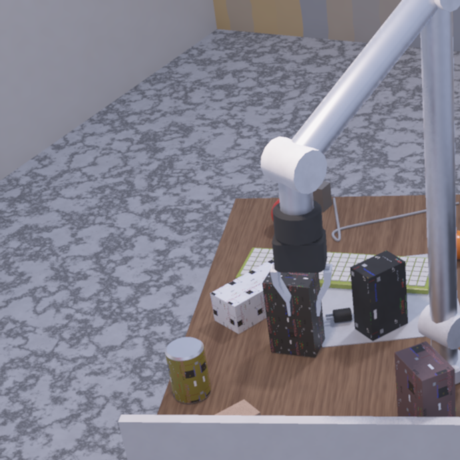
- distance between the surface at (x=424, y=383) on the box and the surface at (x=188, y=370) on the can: 0.48 m
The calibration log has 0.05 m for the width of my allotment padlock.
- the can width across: 0.07 m
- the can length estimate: 0.13 m
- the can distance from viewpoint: 2.06 m
